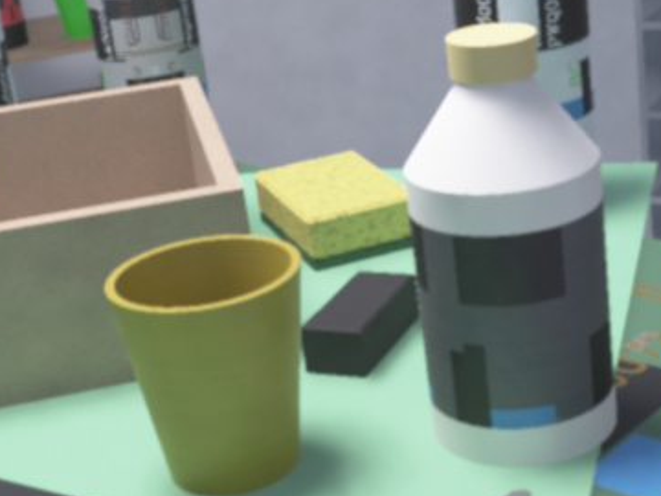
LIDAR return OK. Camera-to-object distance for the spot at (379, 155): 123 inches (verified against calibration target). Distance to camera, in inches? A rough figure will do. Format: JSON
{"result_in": 123}
